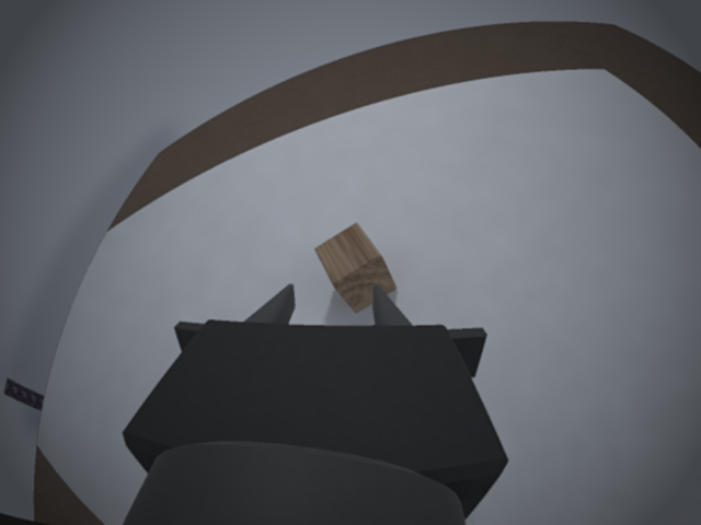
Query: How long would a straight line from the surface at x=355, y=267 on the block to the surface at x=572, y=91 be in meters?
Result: ~0.417 m
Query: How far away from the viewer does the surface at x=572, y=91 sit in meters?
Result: ~0.284 m
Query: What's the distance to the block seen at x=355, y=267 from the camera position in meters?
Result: ~0.188 m
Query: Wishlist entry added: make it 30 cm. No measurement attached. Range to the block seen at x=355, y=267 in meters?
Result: ~0.188 m
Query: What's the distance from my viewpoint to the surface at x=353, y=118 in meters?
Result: ~0.408 m
